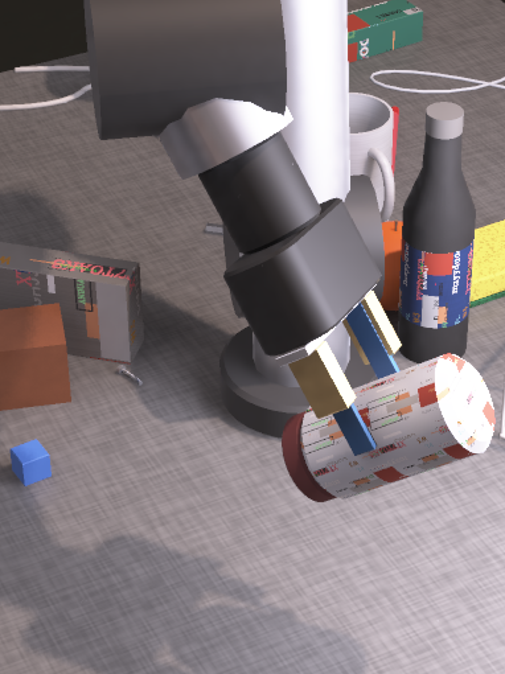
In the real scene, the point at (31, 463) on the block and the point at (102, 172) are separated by 47.2 cm, point to point.
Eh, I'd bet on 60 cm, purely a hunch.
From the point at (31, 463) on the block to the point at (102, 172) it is 47.2 cm.
